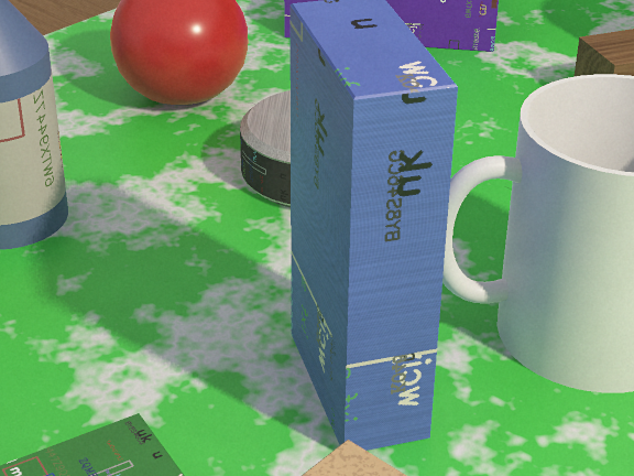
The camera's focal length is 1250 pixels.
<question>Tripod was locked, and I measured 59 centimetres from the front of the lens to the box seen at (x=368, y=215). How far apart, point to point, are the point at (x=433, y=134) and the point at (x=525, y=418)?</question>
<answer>Roughly 20.4 centimetres</answer>
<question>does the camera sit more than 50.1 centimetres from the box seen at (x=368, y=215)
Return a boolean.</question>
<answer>True</answer>
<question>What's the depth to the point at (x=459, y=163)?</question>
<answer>Roughly 93.4 centimetres</answer>
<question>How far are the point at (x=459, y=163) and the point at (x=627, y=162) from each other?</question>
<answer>Roughly 19.3 centimetres</answer>
